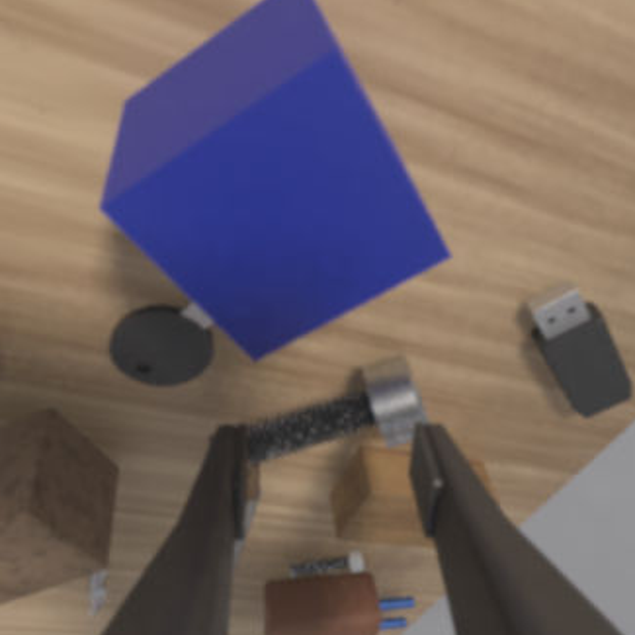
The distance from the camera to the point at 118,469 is 18.2 cm.
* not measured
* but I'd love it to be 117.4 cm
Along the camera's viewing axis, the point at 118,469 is 18.2 cm out.
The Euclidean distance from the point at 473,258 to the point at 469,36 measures 5.2 cm.
